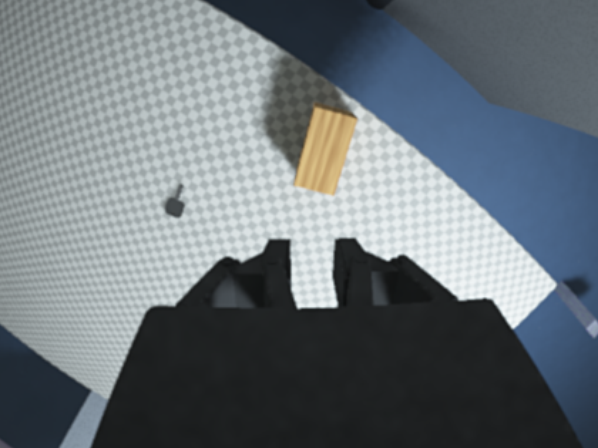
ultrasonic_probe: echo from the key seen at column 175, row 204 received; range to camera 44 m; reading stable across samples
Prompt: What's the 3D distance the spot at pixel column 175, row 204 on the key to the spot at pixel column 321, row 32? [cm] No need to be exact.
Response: approximately 79 cm

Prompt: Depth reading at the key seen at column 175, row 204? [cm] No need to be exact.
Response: That 44 m doesn't fit this picture. I'd estimate 44 cm.

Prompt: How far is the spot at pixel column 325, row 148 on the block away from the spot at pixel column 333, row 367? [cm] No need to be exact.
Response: approximately 31 cm

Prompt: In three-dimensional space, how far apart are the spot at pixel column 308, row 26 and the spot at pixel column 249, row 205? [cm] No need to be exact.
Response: approximately 77 cm

